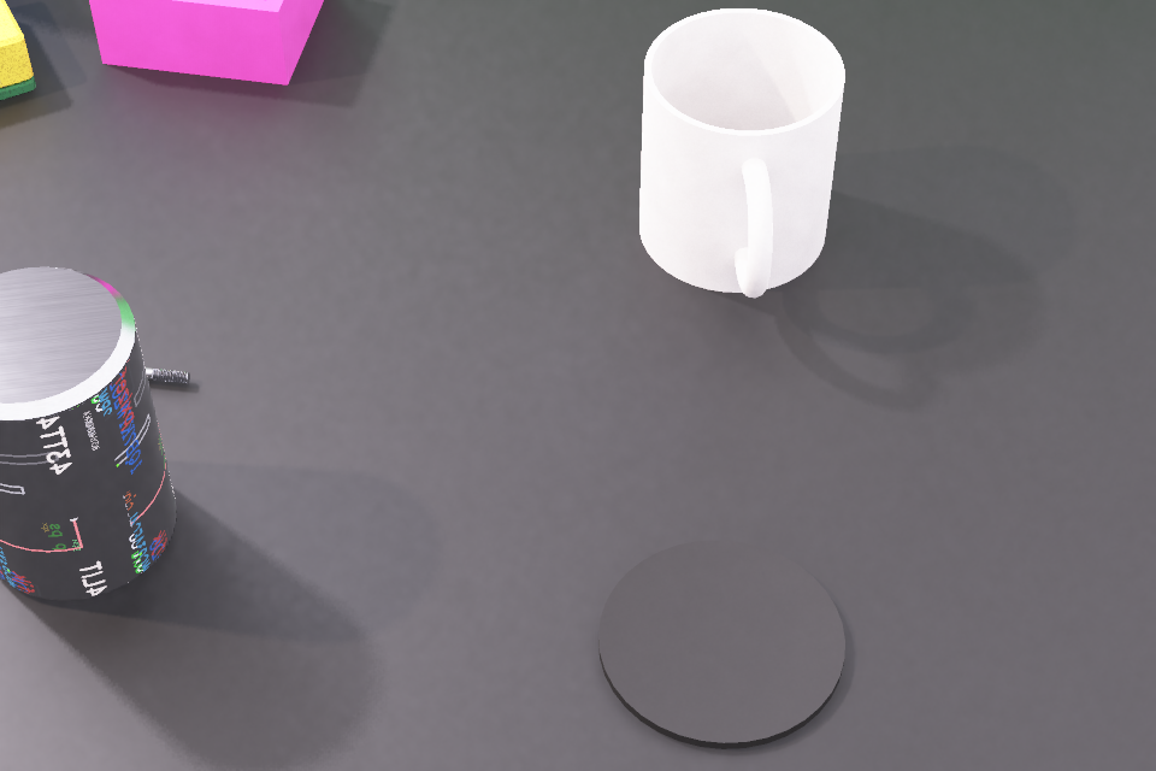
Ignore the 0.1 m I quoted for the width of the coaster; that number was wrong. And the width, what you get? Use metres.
Something like 0.09 m.

